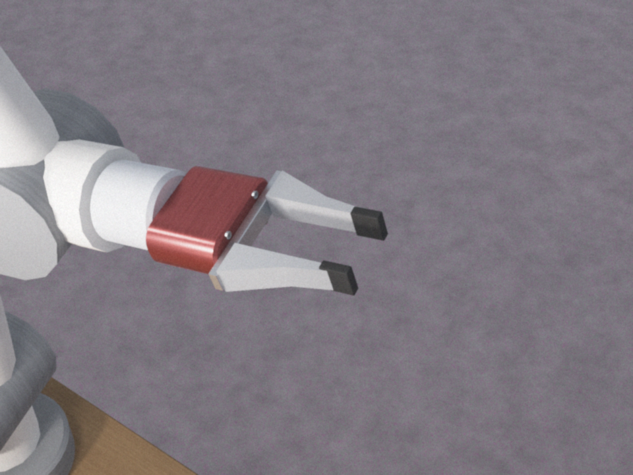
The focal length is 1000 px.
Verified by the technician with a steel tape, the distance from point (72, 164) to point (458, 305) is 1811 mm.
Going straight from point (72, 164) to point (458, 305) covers 1811 mm.
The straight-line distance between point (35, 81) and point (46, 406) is 2361 mm.
